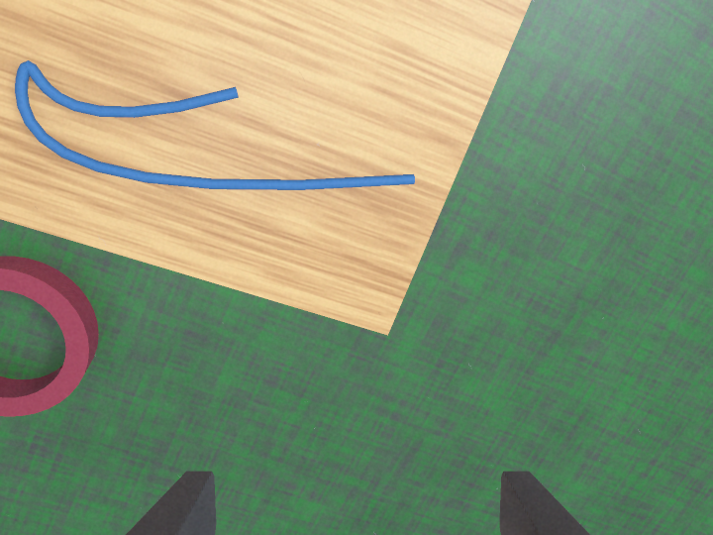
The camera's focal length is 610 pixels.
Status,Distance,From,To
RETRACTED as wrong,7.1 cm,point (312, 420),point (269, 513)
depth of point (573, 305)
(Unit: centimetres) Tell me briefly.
Estimated at 46.2 cm.

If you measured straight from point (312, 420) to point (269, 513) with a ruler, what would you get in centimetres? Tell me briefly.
Somewhere around 9.1 cm.

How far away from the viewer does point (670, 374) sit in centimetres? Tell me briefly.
Estimated at 49.6 cm.

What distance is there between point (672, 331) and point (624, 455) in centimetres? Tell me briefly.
11.6 cm or so.

